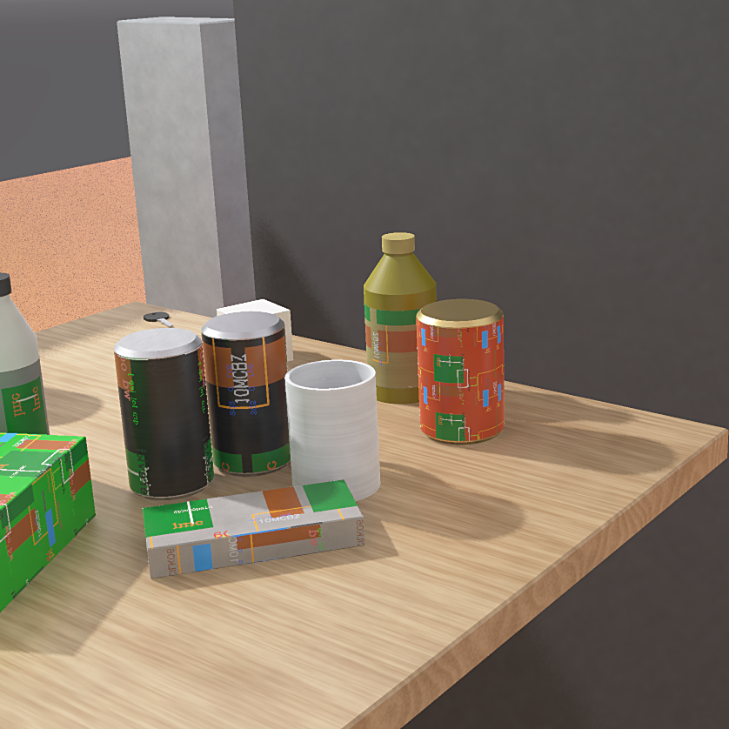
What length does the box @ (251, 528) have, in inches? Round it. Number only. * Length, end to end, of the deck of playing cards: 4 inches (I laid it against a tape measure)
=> 6
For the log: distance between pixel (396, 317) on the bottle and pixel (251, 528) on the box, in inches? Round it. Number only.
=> 12
